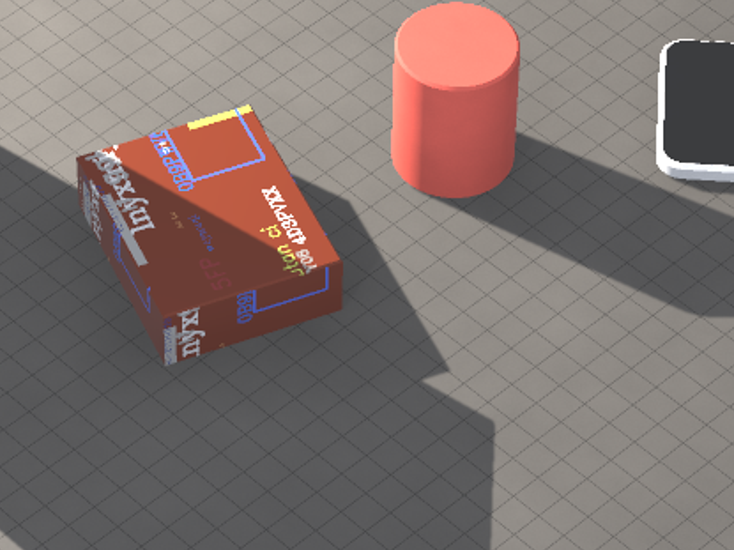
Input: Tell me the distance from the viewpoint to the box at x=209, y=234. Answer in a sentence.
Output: The camera is separated from the box at x=209, y=234 by 4.9 feet.
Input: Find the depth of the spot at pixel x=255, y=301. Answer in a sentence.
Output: The camera depth at the spot at pixel x=255, y=301 is 4.9 feet.
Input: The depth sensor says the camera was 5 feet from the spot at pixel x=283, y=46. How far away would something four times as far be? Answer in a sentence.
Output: It works out to 20 feet.
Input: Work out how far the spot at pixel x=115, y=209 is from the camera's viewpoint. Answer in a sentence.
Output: In camera coordinates, the spot at pixel x=115, y=209 has a depth of 4.7 feet.
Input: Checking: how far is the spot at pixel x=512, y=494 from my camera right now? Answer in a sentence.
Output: The spot at pixel x=512, y=494 sits 4.5 feet from the camera.
